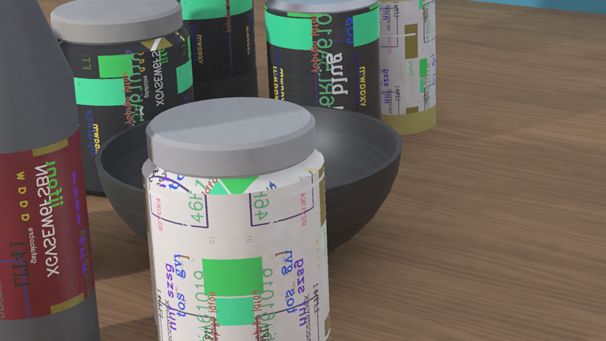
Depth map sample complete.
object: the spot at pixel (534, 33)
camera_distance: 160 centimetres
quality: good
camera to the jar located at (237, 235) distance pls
Approximately 73.8 centimetres.
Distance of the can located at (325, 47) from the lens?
Approximately 110.6 centimetres.
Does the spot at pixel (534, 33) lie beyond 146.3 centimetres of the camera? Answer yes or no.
Yes.
